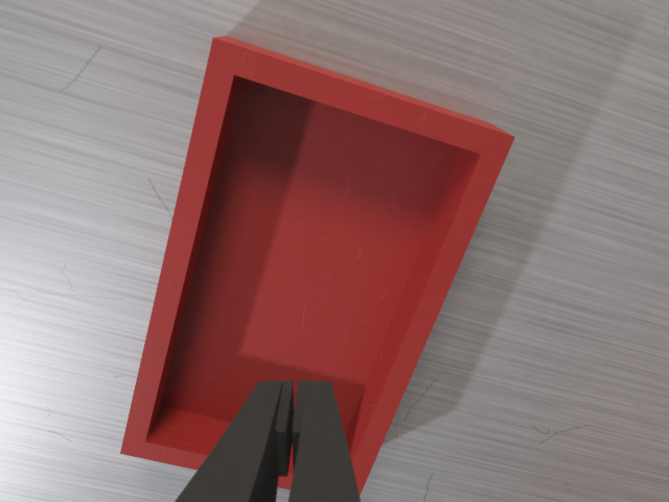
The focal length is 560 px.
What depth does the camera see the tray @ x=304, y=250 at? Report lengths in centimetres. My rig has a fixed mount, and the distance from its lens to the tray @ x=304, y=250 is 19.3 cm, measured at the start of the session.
19.3 cm
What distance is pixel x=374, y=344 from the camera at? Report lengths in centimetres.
roughly 20.8 cm
